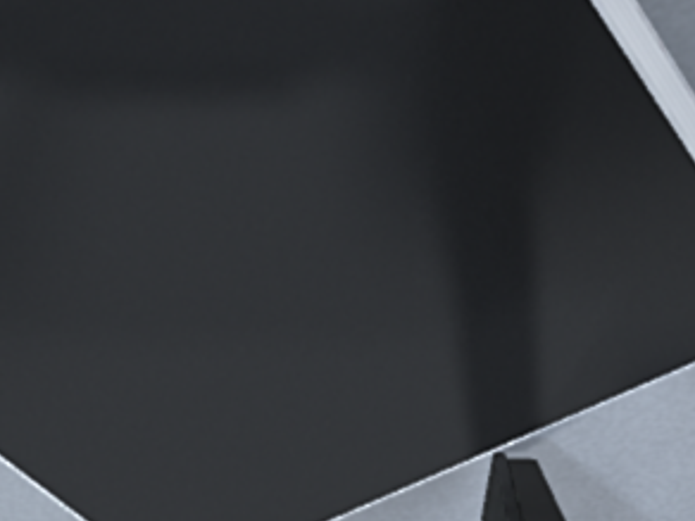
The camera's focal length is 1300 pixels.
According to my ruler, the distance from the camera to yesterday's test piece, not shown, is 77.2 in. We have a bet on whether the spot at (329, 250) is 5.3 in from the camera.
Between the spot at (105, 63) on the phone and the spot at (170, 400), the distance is 1.4 in.
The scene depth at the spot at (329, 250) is 4.1 in.
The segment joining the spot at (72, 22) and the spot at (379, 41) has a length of 0.9 in.
